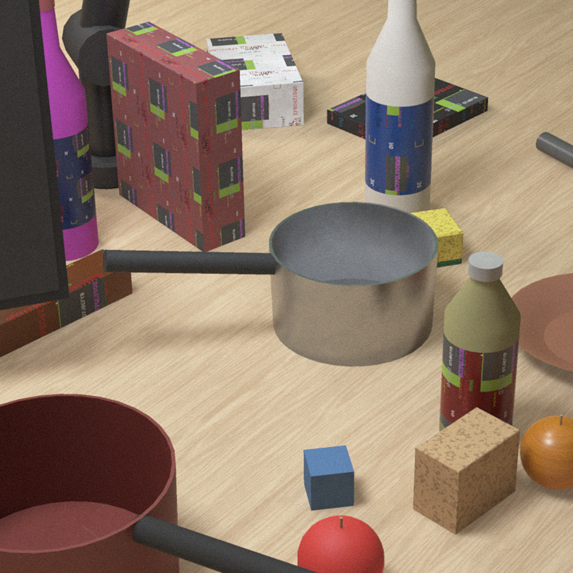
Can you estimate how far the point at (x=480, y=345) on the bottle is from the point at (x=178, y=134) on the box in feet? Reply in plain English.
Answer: Estimated: 1.6 feet.
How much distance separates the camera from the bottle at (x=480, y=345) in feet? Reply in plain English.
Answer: Roughly 4.4 feet from the viewpoint.
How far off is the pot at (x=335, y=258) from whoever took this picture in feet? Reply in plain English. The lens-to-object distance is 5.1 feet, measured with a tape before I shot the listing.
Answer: The depth is 5.1 feet.
